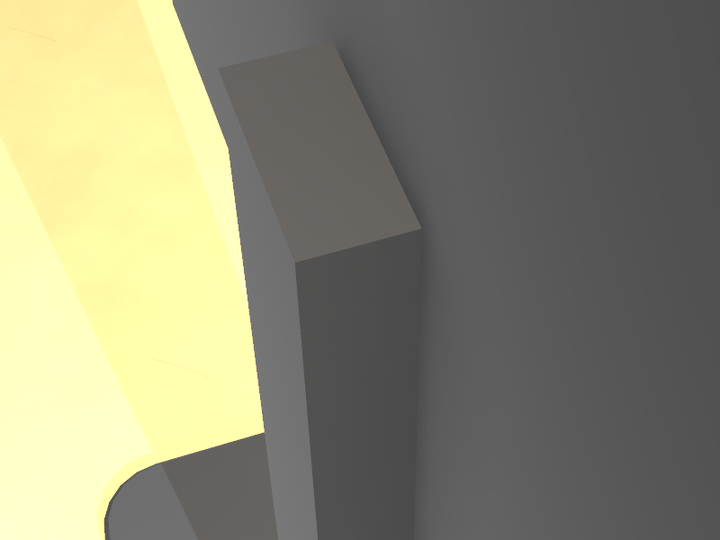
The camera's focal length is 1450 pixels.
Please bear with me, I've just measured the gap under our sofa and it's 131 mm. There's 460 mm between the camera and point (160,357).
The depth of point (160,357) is 460 mm.
